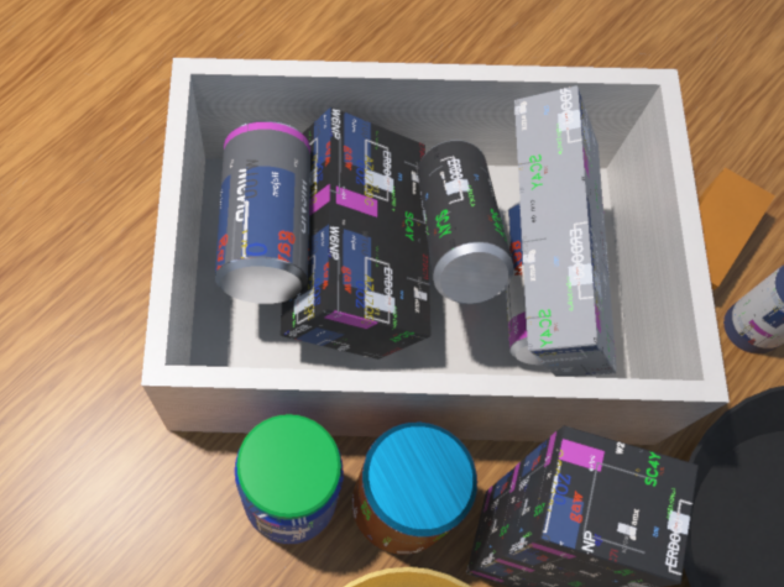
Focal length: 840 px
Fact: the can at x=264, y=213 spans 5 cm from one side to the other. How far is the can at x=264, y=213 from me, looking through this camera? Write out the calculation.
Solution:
Real span = 5.0 cm (given)
Endpoints: (220, 210), (307, 213)
Apparent span = √((307 - 220)² + (213 - 210)²) = 87 px
Depth = focal length · real span / apparent span = 840 · 5.0 / 87 = 48.3 cm
